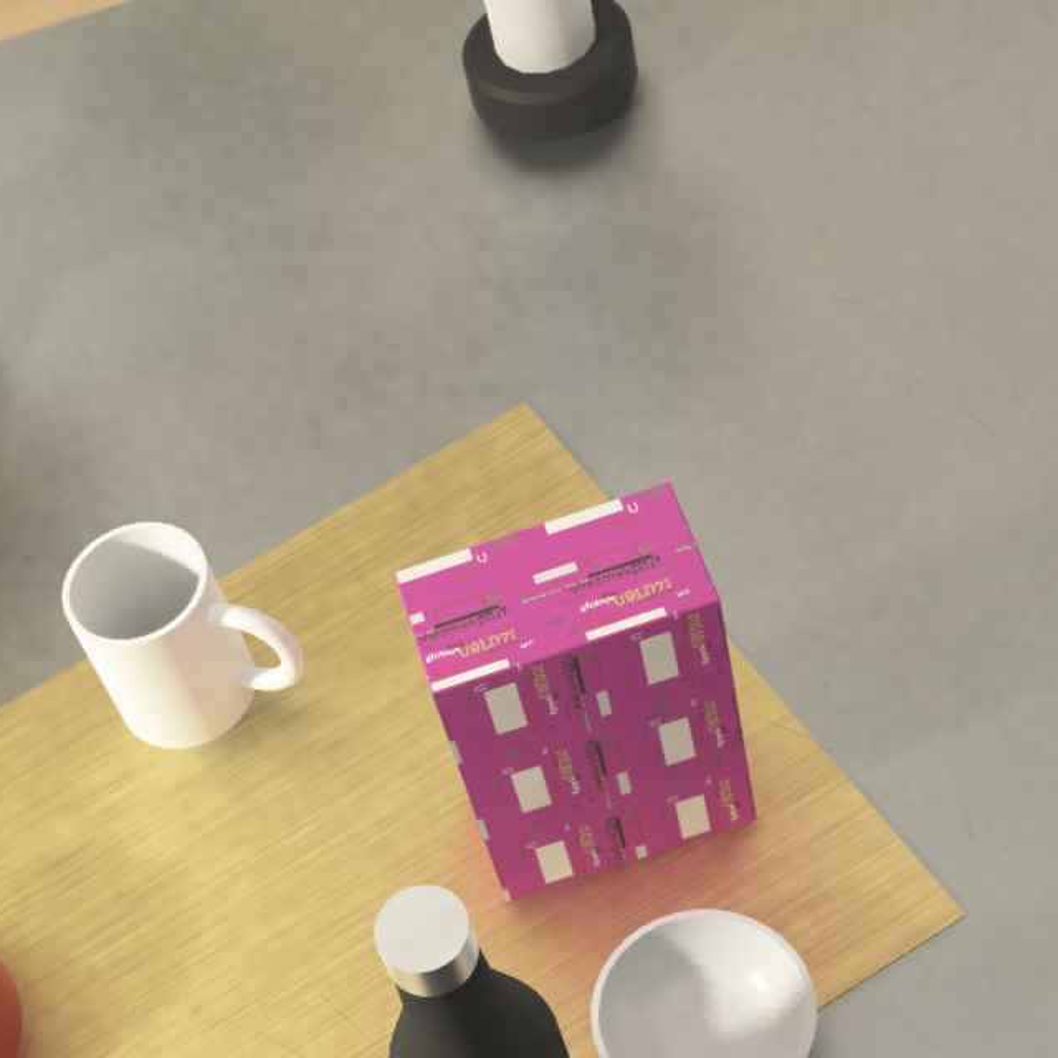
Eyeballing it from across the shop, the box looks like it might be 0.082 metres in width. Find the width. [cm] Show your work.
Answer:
Depth: about 86.9 cm
Edges: (448, 738), (726, 646)
Span in pixels = sqrt((726 - 448)^2 + (738 - 646)^2) = 293 px
Focal length: about 2310 px
Real span = depth * span in pixels / focal length = 86.9 * 293 / 2310 = 11.0 cm
